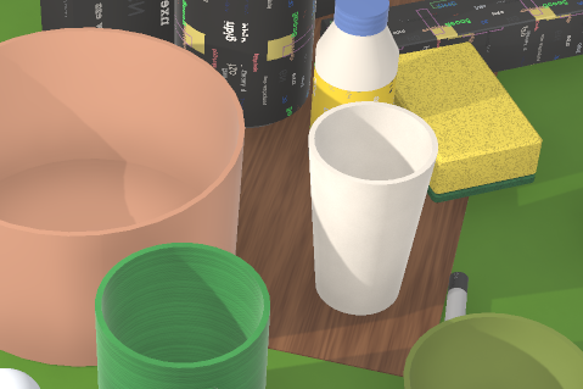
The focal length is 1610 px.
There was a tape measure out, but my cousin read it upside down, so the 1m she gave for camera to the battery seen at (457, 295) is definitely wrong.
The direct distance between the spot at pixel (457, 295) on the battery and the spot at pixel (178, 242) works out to 0.17m.
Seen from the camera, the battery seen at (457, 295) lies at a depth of 0.87m.
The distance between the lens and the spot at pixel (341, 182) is 0.8m.
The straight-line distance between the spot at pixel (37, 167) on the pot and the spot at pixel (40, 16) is 0.16m.
